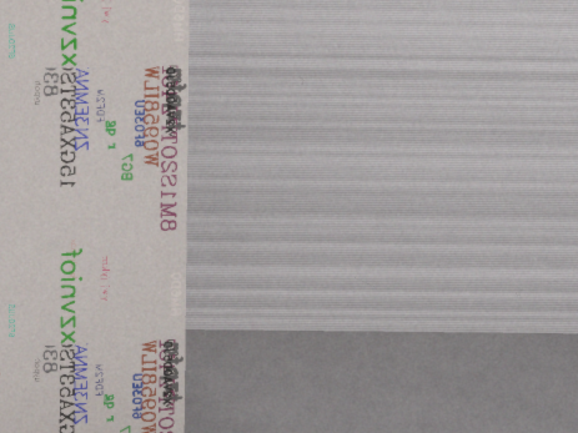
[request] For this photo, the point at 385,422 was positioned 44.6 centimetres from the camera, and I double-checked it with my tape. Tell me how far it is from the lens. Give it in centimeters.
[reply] Depth: 44.6 centimetres.
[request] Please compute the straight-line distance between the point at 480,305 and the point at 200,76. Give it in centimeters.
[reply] I get 6.8 centimetres.
